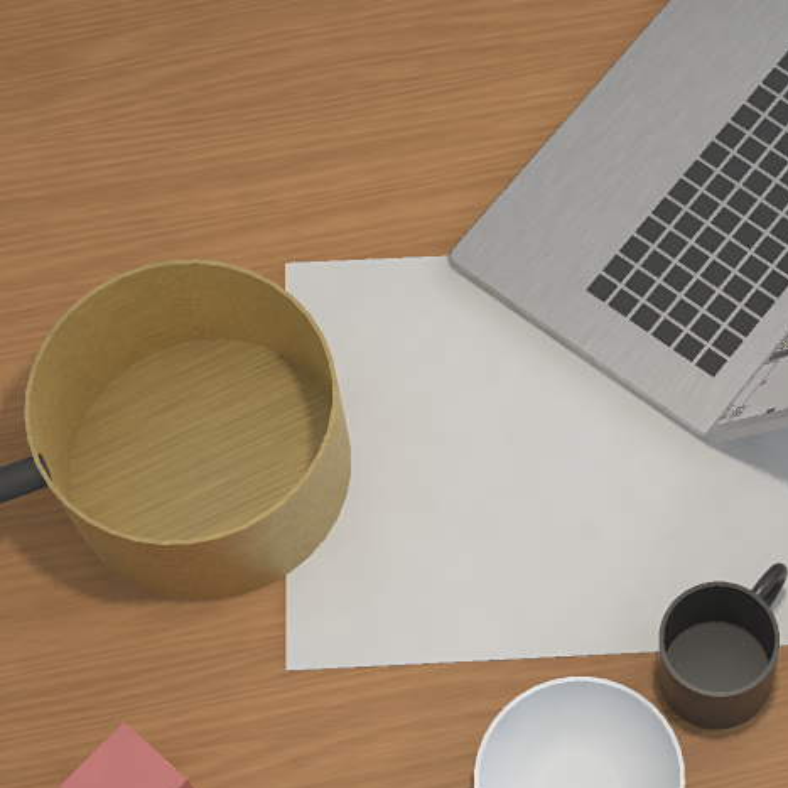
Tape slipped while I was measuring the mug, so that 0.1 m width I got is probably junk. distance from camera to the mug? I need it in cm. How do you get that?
Real size ~ 7.8 cm
Endpoints: (660, 636), (778, 649)
Size in the image = sqrt((778 - 660)**2 + (649 - 636)**2) = 119 px
Focal length ~ 2520 px
Distance from the camera = focal length * real size / size in the image = 2520 * 7.8 / 119 = 165.2 cm
